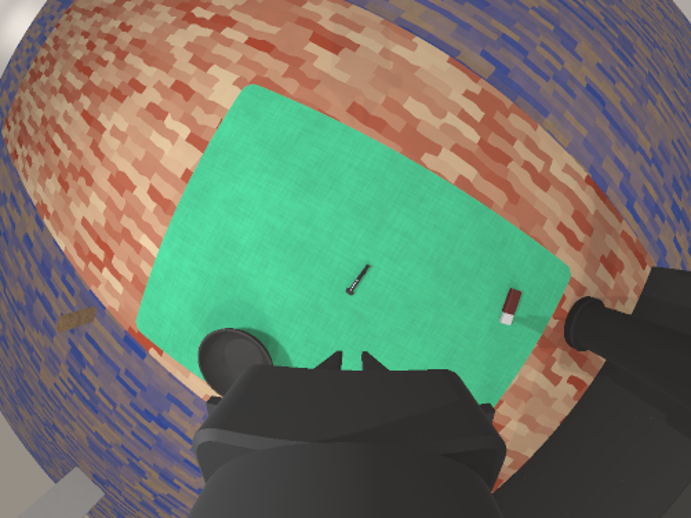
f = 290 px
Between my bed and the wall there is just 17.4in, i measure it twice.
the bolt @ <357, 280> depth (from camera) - 14.5in
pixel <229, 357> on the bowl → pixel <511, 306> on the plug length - 15.9in
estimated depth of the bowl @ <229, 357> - 15.3in
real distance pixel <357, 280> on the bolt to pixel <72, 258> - 21.5in
